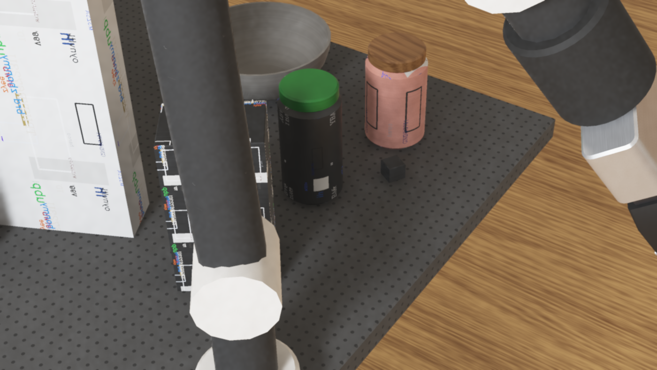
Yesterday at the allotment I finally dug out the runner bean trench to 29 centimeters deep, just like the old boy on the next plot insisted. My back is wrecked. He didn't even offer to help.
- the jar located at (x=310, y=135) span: 14.4 centimeters
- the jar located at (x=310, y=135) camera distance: 97.4 centimeters
